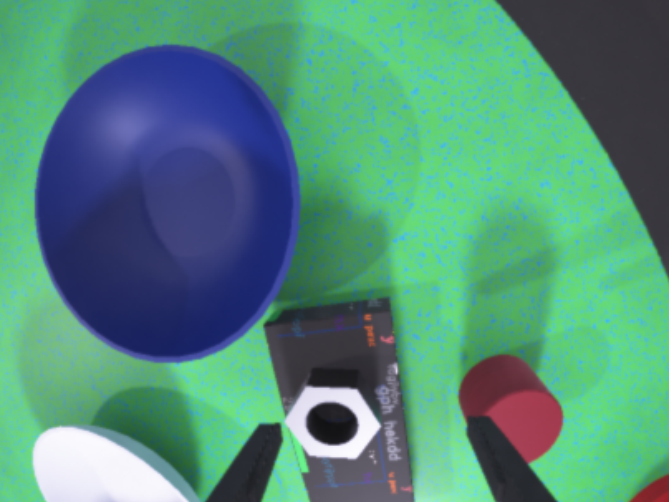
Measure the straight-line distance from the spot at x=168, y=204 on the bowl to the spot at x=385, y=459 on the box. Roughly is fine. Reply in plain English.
Somewhere around 0.18 m.
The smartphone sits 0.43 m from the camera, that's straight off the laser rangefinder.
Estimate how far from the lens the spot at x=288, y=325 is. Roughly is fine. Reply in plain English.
0.19 m or so.
